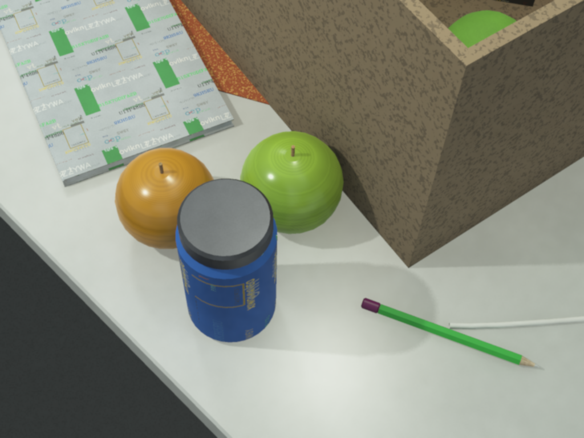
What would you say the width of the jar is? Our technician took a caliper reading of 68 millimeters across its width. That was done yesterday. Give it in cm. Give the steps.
True size = 6.8 cm (your figure)
There's nothing to calculate: the width is 6.8 cm.
